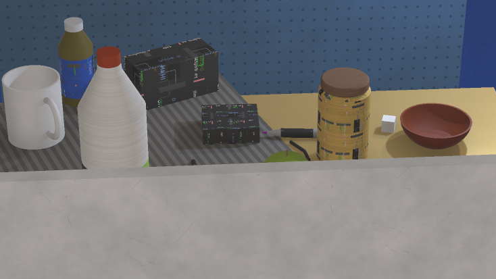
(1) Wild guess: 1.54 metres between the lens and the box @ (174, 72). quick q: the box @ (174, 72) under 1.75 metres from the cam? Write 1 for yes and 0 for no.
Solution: 0
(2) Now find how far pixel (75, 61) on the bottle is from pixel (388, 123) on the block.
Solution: approximately 0.52 metres
